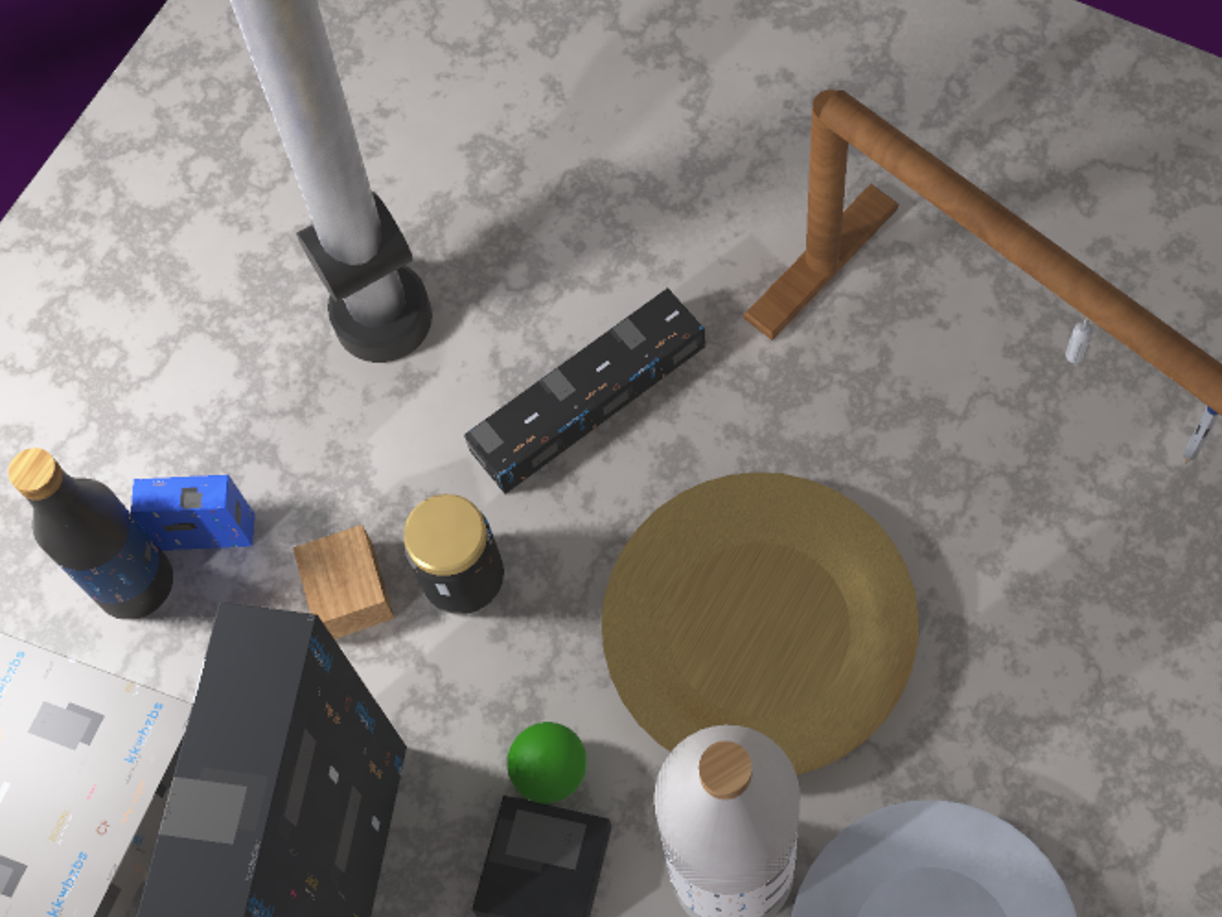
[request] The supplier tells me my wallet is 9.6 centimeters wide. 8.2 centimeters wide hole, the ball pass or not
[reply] Yep
